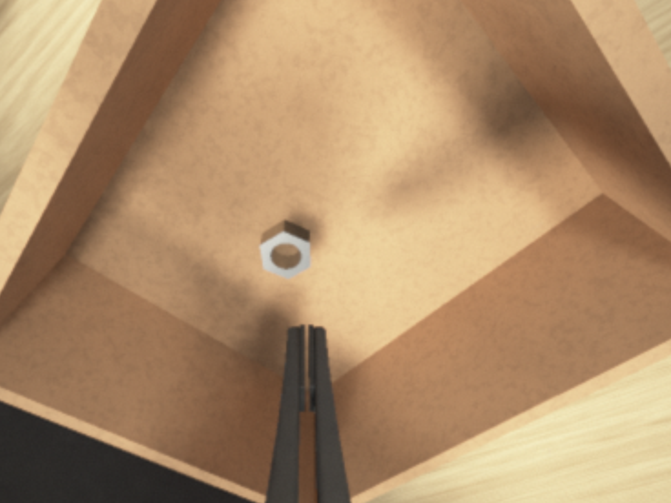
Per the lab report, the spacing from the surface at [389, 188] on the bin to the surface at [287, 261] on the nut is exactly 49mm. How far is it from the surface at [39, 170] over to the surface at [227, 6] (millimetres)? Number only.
74
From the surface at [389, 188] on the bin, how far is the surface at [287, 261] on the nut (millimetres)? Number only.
49
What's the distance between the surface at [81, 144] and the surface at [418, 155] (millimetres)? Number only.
106
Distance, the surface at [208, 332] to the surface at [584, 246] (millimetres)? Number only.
160
